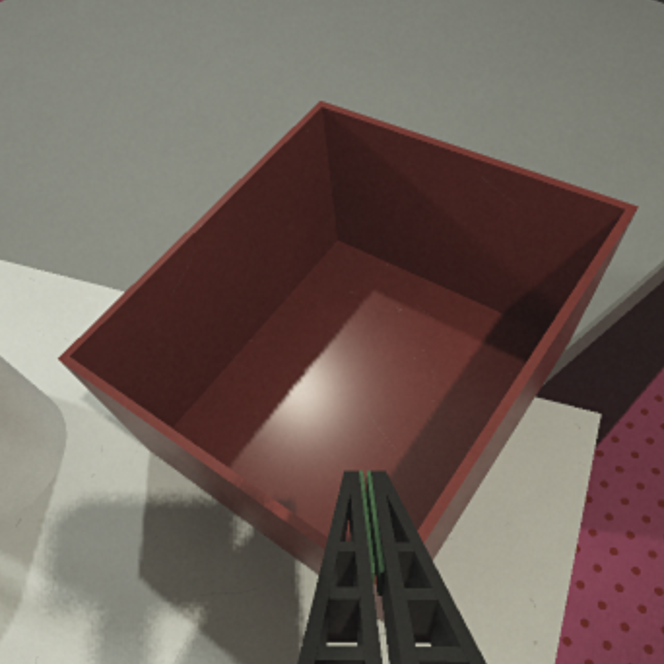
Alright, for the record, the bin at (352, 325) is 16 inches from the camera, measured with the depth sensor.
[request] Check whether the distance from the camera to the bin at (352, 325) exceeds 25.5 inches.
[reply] nope
